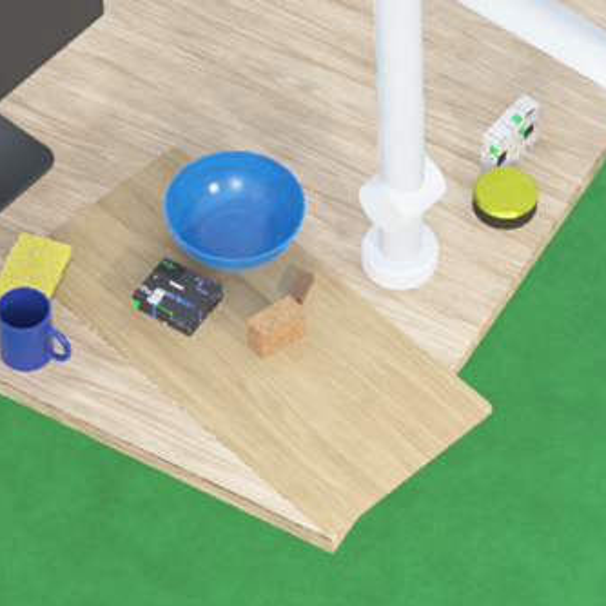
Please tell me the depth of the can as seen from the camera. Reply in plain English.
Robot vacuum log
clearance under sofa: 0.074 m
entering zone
The camera is 5.34 m from the can.
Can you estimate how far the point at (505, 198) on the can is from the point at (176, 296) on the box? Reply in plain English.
approx 0.45 m
